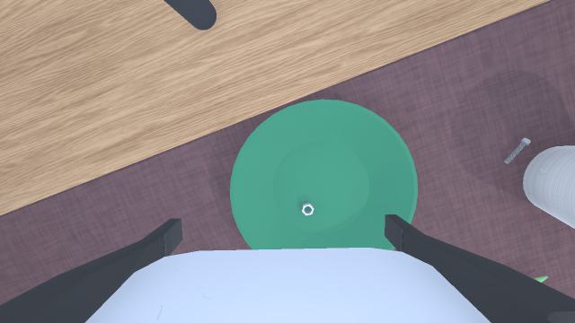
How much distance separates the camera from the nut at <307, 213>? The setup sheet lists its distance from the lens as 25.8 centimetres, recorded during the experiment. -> 25.8 centimetres
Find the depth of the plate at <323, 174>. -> 25.6 centimetres
